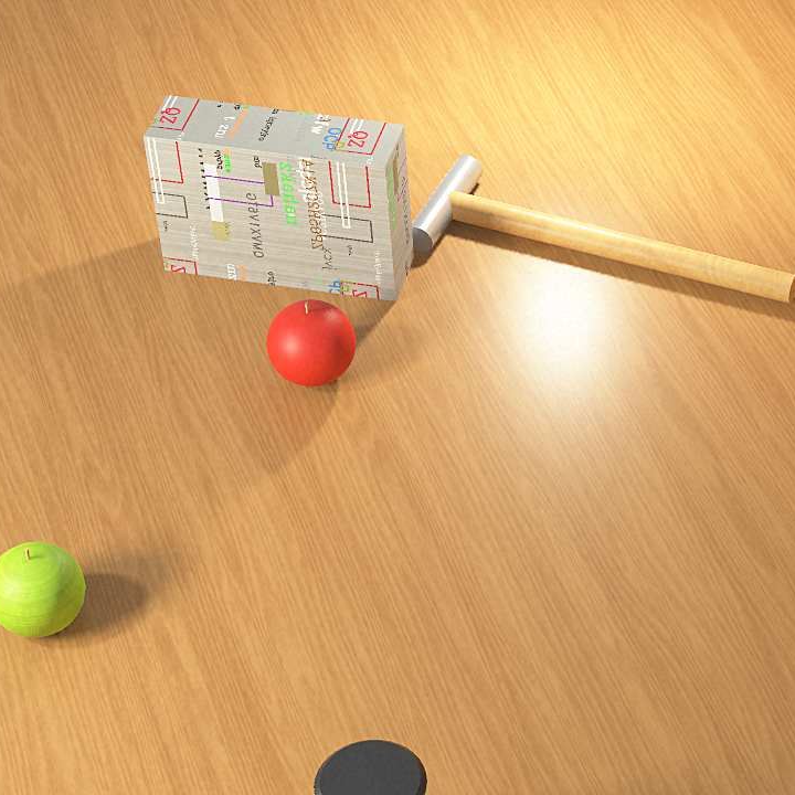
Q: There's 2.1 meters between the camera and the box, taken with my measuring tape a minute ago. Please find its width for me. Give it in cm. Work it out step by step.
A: Depth = 210.0 cm (from the question)
Edge pixels: (150, 181), (410, 214)
Apparent size = sqrt((410 - 150)^2 + (214 - 181)^2) = 262 px
Focal length: about 2550 px
Real size = depth * apparent size / focal length = 210.0 * 262 / 2550 = 21.6 cm
